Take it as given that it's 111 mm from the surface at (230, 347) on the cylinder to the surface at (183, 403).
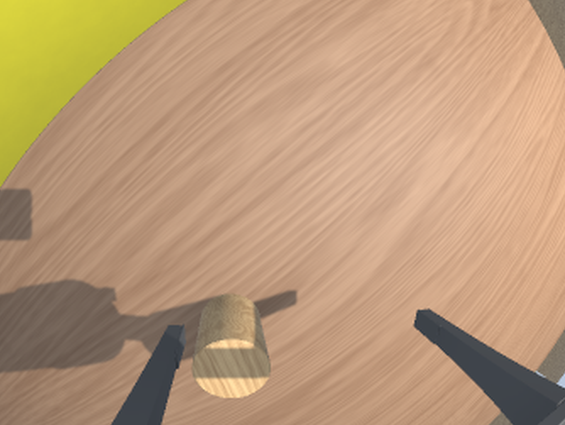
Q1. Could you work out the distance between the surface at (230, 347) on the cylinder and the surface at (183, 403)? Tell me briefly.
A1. The surface at (230, 347) on the cylinder and the surface at (183, 403) are 111 mm apart.

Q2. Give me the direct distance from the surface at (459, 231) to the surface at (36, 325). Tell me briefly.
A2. From the surface at (459, 231) to the surface at (36, 325) it is 325 mm.

